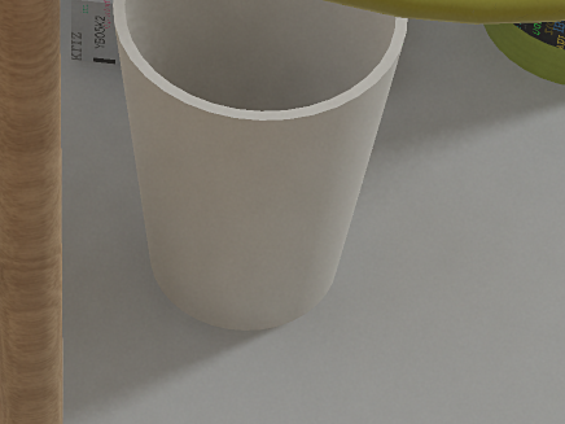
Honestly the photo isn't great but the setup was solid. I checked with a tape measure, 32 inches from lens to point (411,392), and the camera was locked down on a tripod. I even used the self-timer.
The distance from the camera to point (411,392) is 32 inches.
